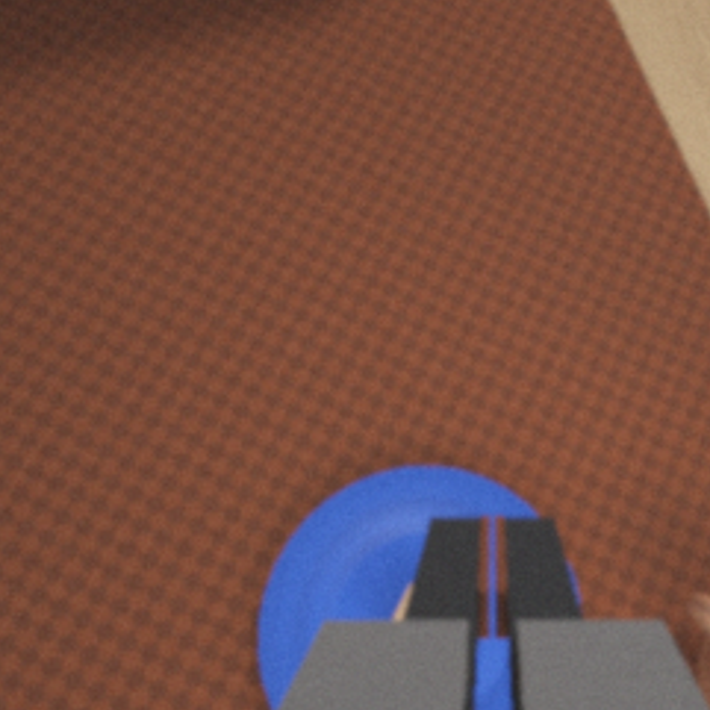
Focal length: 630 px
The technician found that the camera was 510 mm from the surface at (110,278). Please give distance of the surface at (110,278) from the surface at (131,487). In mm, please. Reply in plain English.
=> The distance from the surface at (110,278) to the surface at (131,487) is 155 mm.
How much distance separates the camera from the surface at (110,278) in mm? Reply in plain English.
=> The depth at the surface at (110,278) is 510 mm.
